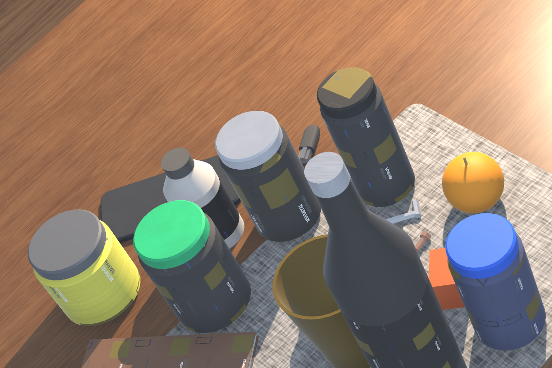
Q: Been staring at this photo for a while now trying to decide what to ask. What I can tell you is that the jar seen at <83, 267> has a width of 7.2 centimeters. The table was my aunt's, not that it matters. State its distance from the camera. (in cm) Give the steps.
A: True size ≈ 7.2 cm (your figure)
Opposite edges: (50, 294), (118, 240)
Apparent size = √((118 − 50)² + (294 − 240)²) = 87 px
Focal length ≈ 1340 px
Depth = focal length × true size ÷ apparent size = 1340 × 7.2 ÷ 87 = 110.9 cm
